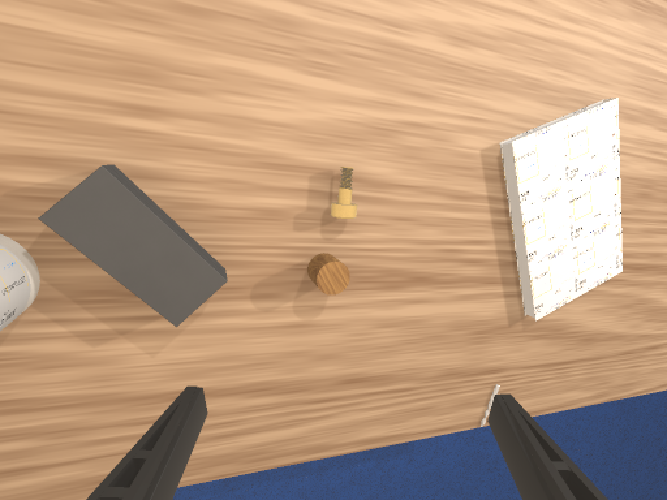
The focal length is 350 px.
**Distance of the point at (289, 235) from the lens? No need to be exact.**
31 centimetres

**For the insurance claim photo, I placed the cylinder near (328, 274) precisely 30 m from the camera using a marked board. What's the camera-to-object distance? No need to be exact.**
About 30 centimetres, going by the photo. Is 30 m a typo?

